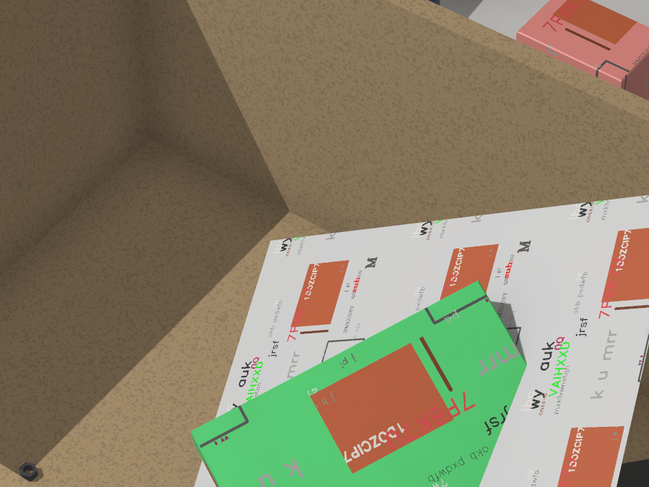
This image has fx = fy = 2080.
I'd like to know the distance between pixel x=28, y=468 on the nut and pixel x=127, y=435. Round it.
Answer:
6 cm
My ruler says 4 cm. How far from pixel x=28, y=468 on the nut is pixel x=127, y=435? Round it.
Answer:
4 cm
